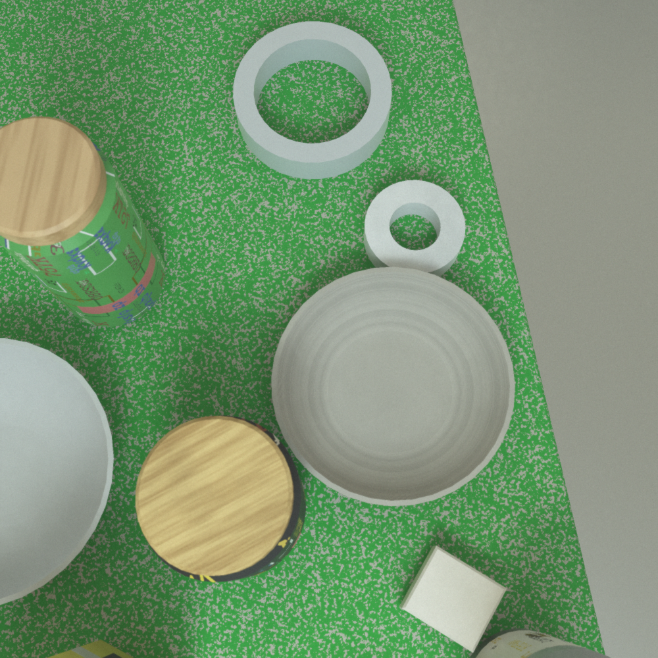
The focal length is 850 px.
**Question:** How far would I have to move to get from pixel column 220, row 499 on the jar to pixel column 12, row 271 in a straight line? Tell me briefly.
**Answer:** Close to 24 centimetres.

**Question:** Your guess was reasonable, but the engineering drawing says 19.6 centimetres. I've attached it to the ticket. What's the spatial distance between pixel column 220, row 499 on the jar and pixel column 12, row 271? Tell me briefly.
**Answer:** I get 19.6 centimetres.

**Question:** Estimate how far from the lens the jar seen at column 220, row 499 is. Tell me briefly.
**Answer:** That's 32.2 centimetres.

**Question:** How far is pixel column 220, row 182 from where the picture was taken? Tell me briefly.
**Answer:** That's 45.4 centimetres.

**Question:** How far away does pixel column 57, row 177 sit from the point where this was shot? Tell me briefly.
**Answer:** Depth: 32 centimetres.

